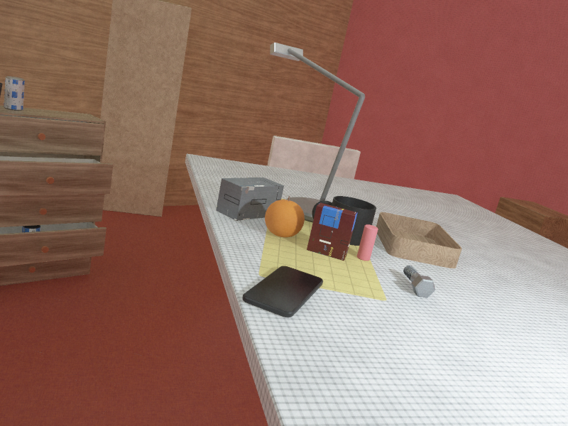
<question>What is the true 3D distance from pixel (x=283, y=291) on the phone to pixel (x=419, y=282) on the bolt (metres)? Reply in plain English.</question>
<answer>Measured in 3D, the distance from pixel (x=283, y=291) on the phone to pixel (x=419, y=282) on the bolt is 0.242 m.</answer>
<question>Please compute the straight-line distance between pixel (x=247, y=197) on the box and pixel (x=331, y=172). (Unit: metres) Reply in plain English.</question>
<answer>The distance from pixel (x=247, y=197) on the box to pixel (x=331, y=172) is 0.23 m.</answer>
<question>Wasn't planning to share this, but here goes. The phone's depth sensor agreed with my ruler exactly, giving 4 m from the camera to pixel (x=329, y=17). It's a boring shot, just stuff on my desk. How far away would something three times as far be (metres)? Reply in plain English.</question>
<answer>That would be 12 m.</answer>
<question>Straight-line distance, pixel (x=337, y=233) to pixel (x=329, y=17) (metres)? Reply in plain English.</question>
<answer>The distance from pixel (x=337, y=233) to pixel (x=329, y=17) is 3.514 m.</answer>
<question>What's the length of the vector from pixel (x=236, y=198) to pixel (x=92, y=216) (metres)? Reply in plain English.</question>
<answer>The 3D distance between pixel (x=236, y=198) and pixel (x=92, y=216) comes to 1.338 m.</answer>
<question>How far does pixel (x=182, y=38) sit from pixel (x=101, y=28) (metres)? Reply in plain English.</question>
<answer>Going straight from pixel (x=101, y=28) to pixel (x=182, y=38) covers 0.455 m.</answer>
